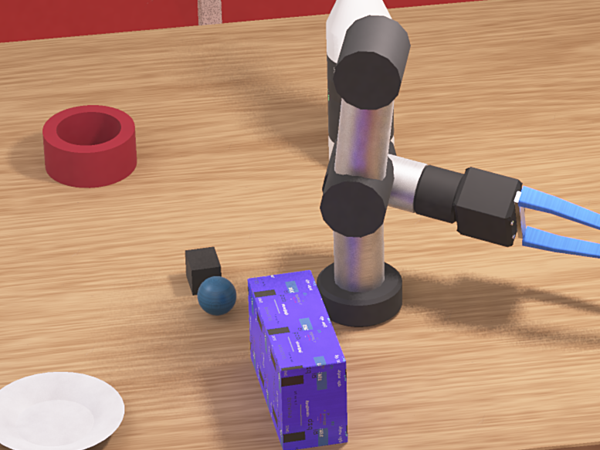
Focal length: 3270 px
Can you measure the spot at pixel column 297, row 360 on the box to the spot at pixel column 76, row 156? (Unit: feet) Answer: Just about 1.9 feet.
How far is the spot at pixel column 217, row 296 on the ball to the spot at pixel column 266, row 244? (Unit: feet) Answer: About 0.5 feet.
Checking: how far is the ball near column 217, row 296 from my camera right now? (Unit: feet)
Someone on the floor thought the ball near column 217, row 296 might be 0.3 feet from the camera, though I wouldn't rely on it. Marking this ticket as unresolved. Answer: That's 11.6 feet.
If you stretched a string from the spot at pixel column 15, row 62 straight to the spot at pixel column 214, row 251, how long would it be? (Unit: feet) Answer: Just about 1.8 feet.
